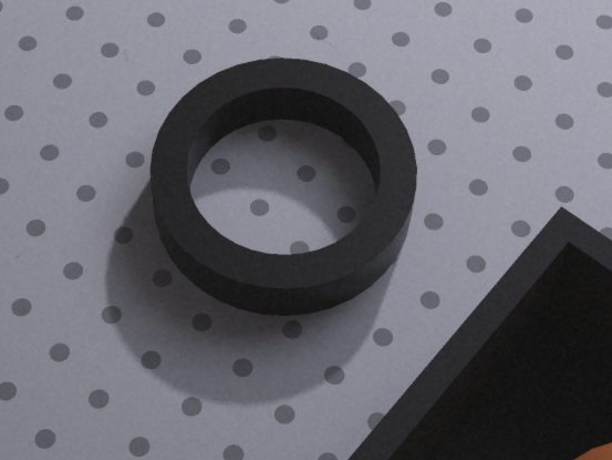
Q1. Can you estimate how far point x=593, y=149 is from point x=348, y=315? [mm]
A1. 129 mm

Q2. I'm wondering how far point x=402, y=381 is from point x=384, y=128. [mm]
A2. 102 mm

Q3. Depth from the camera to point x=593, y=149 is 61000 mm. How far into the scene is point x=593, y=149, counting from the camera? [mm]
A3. Roughly 664 mm. The 61000 mm figure must have the wrong number or unit.

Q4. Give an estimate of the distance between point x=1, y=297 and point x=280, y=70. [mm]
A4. 144 mm

